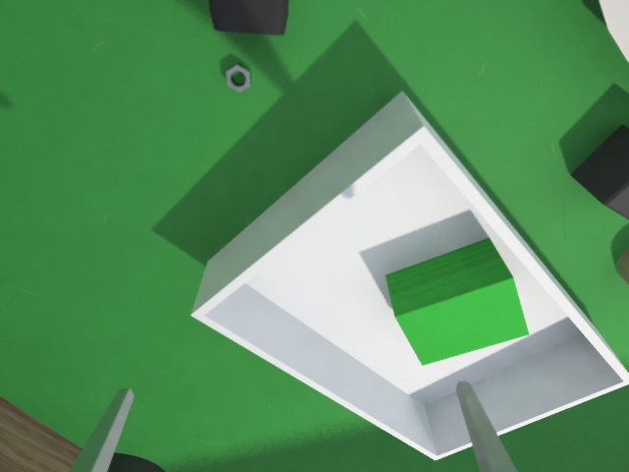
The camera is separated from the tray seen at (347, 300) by 24.7 centimetres.
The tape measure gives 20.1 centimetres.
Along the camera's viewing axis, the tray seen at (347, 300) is 20.1 centimetres out.
